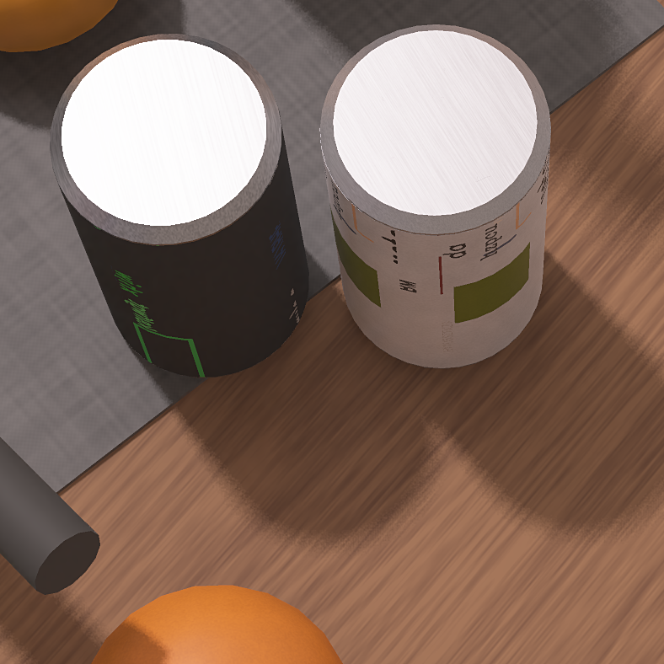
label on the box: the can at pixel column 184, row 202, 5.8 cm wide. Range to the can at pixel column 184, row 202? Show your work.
Physical size = 5.8 cm (from the question)
Endpoints: (75, 226), (292, 186)
Size in the image = √((292 - 75)² + (226 - 186)²) = 221 px
Focal length ≈ 2450 px
Distance from the camera = focal length × physical size / size in the image = 2450 × 5.8 / 221 = 64.3 cm
